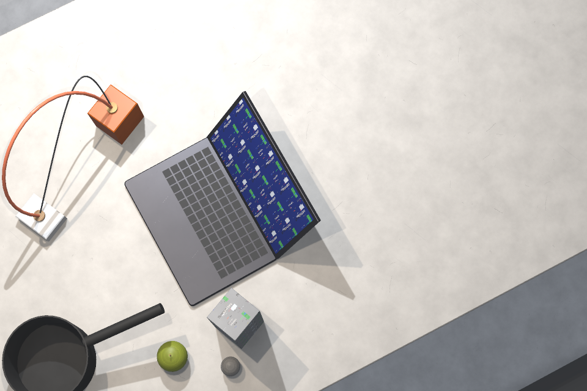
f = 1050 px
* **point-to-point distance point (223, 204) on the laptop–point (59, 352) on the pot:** 0.45 meters
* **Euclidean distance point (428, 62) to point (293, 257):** 0.52 meters
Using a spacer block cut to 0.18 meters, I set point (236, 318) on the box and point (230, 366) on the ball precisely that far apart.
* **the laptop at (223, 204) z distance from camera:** 2.27 meters
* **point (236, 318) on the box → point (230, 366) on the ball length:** 0.18 meters
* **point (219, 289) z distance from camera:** 2.23 meters
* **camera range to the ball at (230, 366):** 2.17 meters
